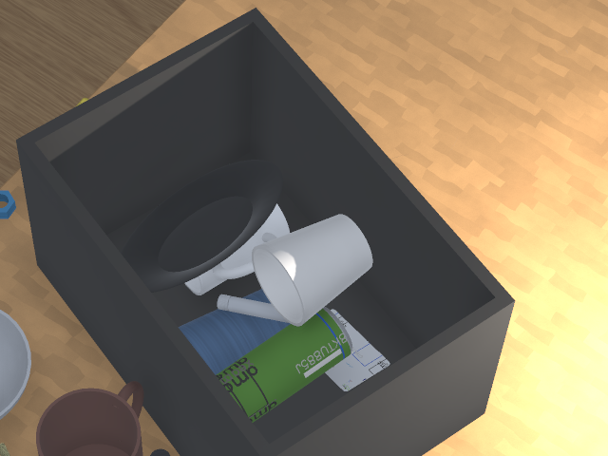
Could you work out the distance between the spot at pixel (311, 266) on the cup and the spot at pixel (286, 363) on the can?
Around 0.09 m
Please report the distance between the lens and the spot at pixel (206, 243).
Around 1.74 m
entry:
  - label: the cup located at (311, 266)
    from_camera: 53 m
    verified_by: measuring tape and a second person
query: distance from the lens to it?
It looks closer to 1.64 m, so I'd double-check that 53 m.
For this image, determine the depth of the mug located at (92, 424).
Around 1.71 m
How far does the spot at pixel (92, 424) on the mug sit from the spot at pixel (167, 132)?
Around 0.29 m
